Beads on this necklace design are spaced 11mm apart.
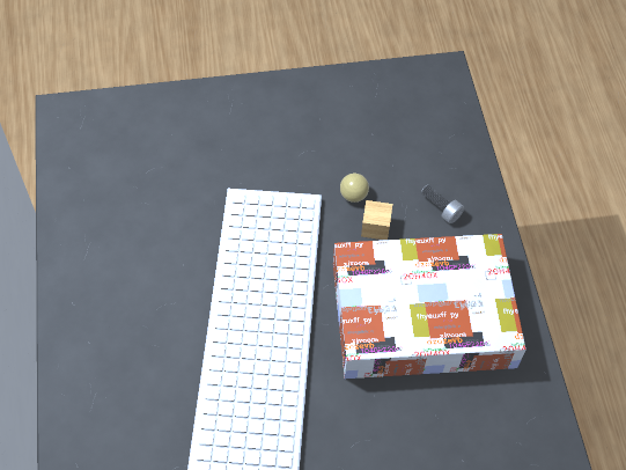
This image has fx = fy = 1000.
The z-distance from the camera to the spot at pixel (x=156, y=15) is 2485mm.
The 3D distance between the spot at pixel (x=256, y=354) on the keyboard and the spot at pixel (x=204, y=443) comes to 130mm.
